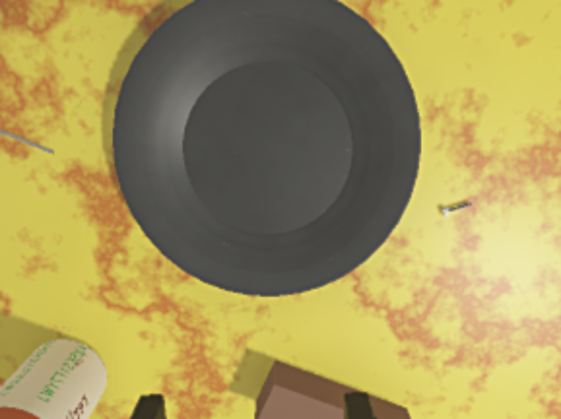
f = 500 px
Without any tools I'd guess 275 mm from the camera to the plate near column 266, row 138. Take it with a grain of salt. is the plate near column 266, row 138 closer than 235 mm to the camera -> no
